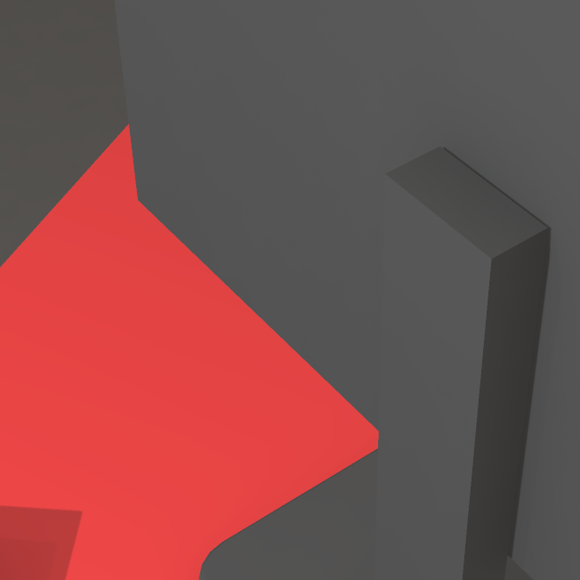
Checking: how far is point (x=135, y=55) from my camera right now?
726 mm.
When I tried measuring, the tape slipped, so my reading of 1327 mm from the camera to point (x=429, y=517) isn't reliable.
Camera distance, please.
618 mm.
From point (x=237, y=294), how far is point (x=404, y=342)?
191 mm.
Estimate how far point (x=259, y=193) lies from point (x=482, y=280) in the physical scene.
194 mm.
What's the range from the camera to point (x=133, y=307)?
886 mm.
